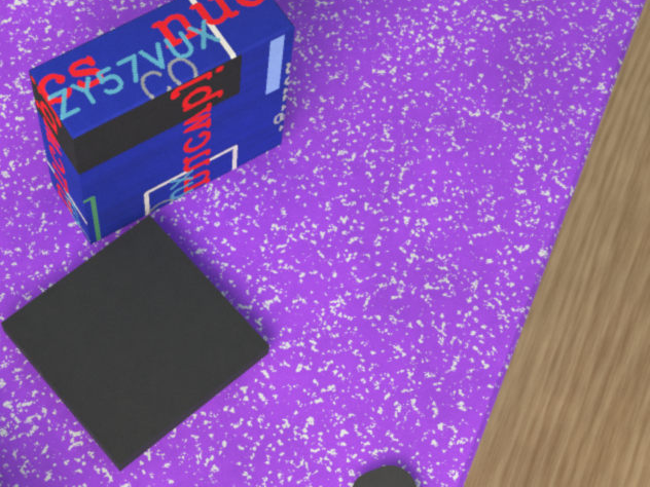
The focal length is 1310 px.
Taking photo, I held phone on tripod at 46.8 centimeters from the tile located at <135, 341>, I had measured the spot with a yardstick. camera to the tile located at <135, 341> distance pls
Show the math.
Depth = 46.8 cm (given)
There's nothing to calculate: the depth is 46.8 cm.
